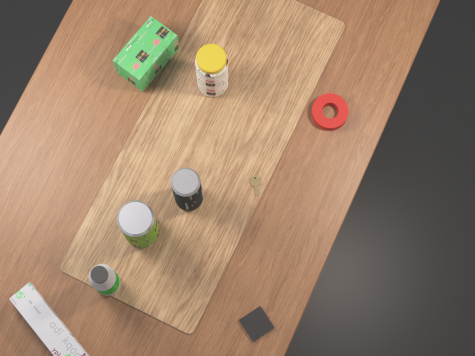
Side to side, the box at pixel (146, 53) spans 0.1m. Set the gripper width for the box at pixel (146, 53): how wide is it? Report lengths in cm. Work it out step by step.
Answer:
Real span ~ 10.0 cm (your figure)
There's nothing to calculate: the width is 10.0 cm.
